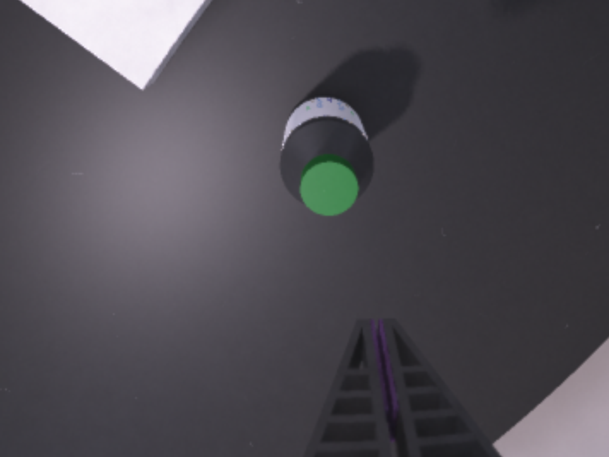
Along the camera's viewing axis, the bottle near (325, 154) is 258 millimetres out.
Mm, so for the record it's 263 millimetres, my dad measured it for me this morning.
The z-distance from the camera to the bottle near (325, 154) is 263 millimetres.
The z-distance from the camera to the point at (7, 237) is 410 millimetres.
